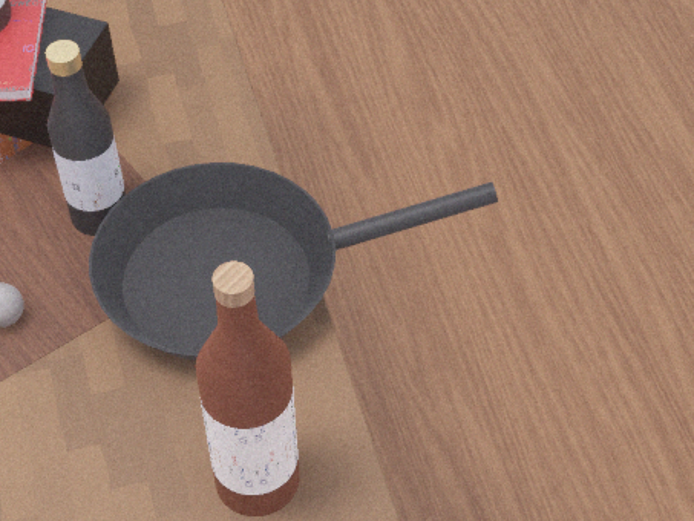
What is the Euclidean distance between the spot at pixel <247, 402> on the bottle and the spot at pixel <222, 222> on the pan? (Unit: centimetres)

38.2 cm

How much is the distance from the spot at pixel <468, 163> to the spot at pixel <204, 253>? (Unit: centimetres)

117.8 cm

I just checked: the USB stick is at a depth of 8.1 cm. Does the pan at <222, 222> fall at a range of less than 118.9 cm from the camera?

No

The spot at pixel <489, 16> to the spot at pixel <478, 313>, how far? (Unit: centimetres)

73.2 cm

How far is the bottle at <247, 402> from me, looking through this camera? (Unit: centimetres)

108.9 cm

